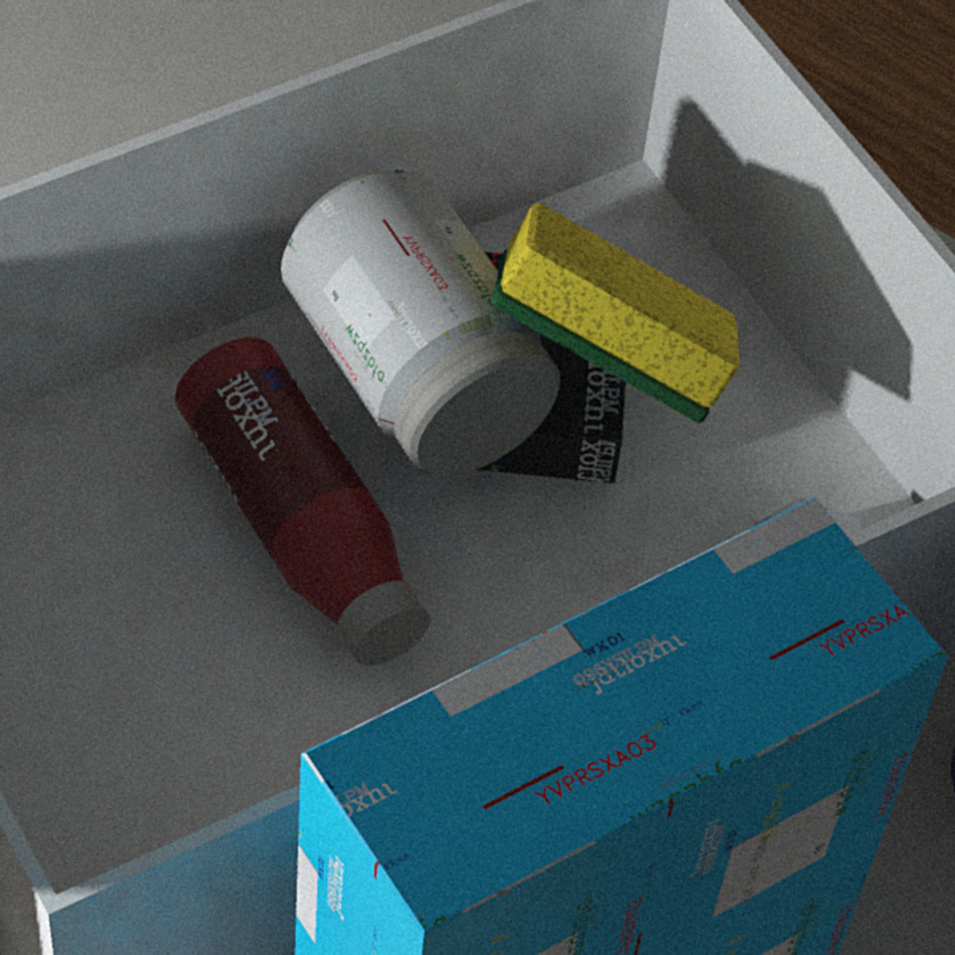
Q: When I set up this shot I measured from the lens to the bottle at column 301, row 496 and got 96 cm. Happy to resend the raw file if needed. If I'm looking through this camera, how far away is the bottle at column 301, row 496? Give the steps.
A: Depth ≈ 96.0 cm (from the question)
So the depth is 96.0 cm.
